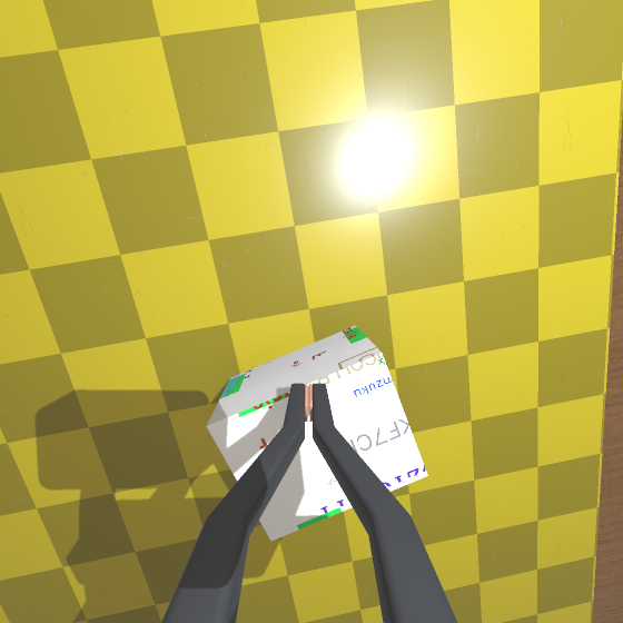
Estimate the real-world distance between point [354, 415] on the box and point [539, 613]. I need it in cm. 34
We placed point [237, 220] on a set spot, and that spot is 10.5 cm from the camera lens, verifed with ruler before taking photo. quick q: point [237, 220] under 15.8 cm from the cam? Yes.
